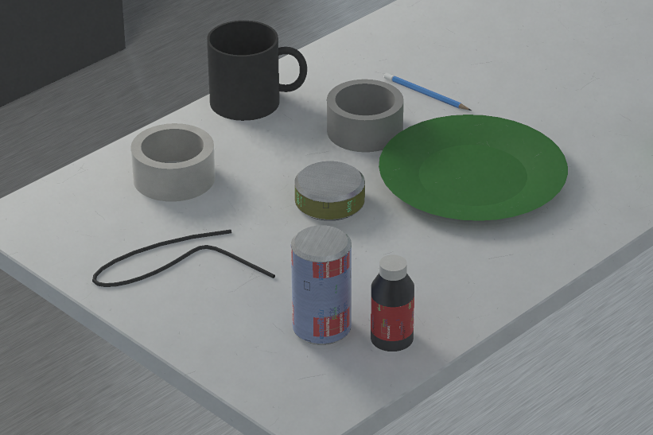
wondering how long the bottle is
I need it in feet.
0.4 ft
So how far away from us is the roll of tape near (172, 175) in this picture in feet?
8.4 ft
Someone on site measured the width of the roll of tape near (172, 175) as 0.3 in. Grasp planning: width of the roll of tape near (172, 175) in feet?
Roughly 0.3 ft. The 0.3 in figure must have the wrong number or unit.
